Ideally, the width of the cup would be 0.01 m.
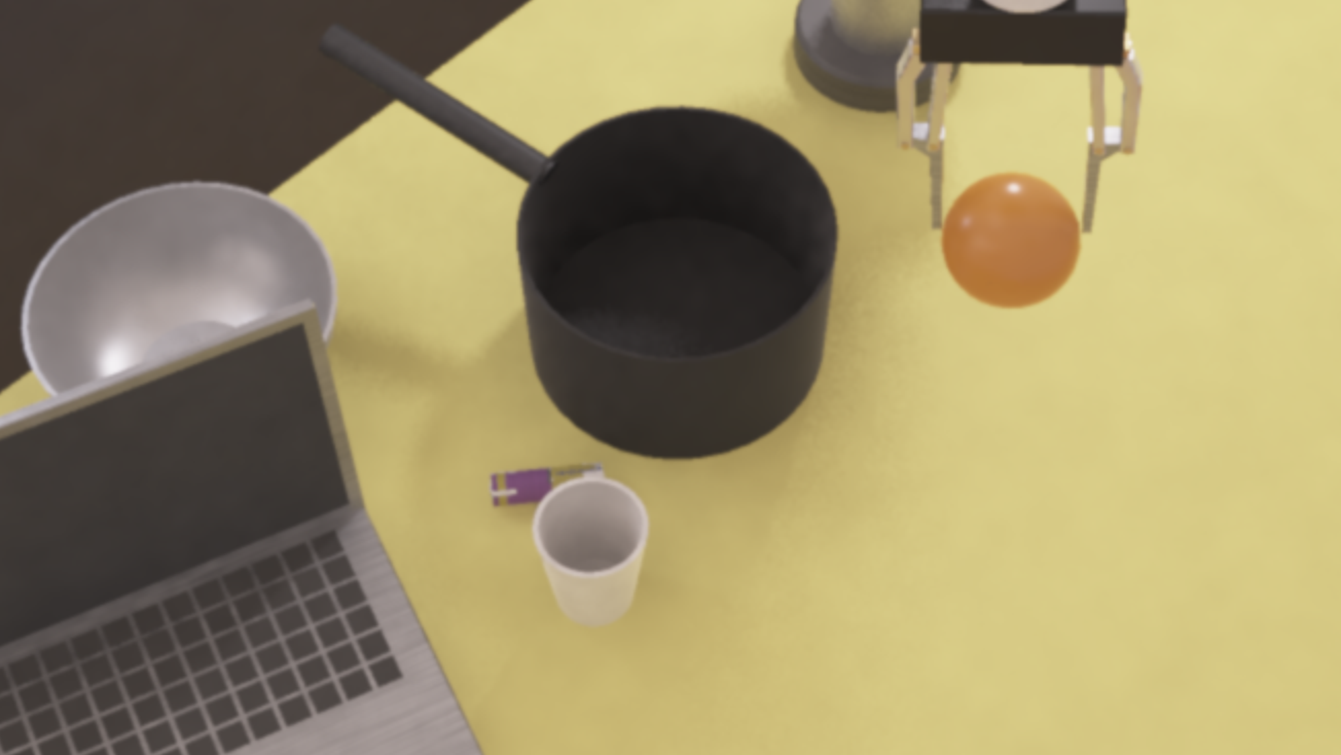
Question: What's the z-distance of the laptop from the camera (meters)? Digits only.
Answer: 1.41

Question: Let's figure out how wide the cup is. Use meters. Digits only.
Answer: 0.06

